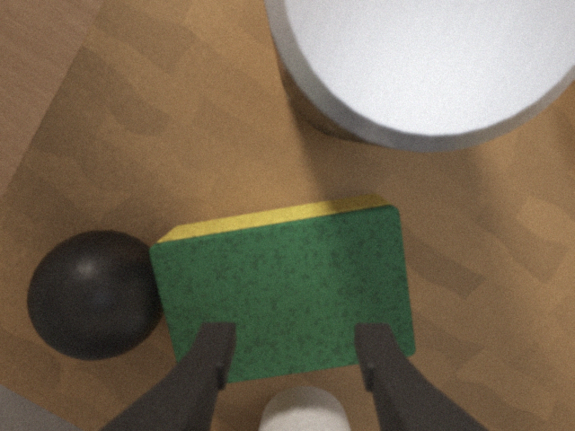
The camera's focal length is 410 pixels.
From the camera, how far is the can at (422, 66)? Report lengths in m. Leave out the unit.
0.084
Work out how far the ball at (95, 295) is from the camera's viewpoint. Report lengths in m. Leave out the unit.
0.155
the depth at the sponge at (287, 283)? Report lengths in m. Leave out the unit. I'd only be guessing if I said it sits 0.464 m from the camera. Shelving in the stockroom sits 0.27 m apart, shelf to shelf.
0.17
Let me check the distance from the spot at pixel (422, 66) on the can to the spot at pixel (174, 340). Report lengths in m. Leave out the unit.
0.147
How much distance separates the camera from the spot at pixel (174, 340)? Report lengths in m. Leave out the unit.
0.176
